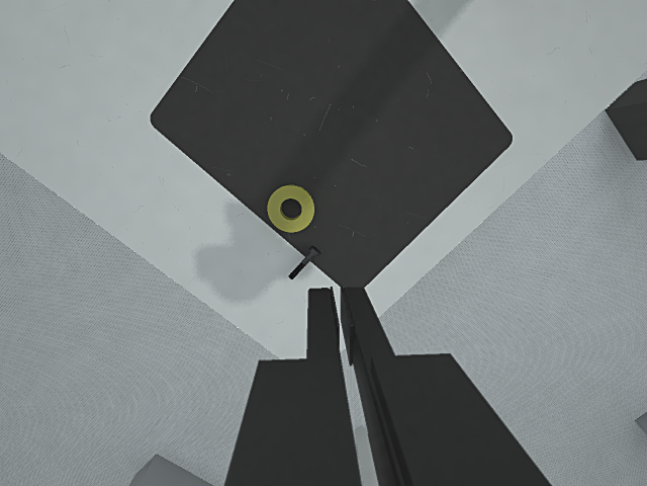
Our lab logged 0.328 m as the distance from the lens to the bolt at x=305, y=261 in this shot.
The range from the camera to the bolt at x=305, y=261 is 0.328 m.
